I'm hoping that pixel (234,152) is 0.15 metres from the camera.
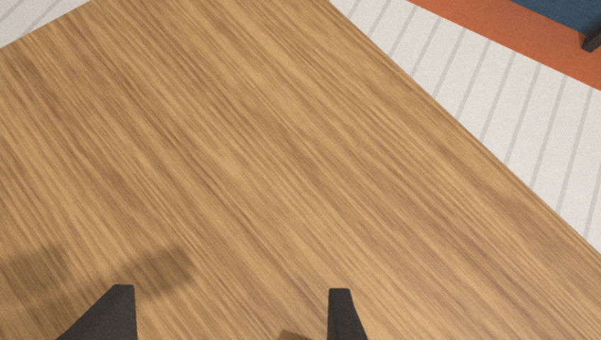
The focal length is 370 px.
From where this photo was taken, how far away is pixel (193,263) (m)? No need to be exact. Pixel (193,263) sits about 0.22 metres away.
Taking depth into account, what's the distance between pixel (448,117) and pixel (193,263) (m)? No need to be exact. 0.2 metres
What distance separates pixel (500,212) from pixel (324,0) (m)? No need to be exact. That's roughly 0.2 metres.
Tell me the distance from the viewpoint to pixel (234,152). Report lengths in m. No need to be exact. Roughly 0.24 metres from the viewpoint.
